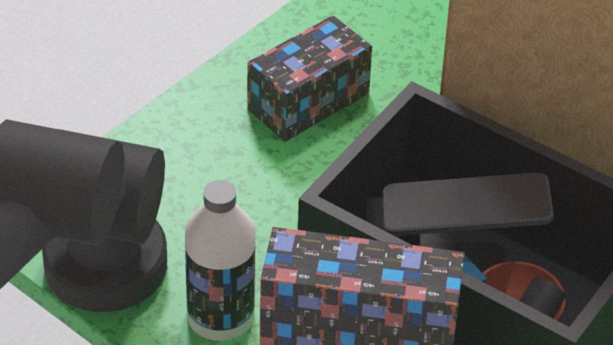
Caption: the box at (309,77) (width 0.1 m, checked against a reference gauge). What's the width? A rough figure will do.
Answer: 0.1 m
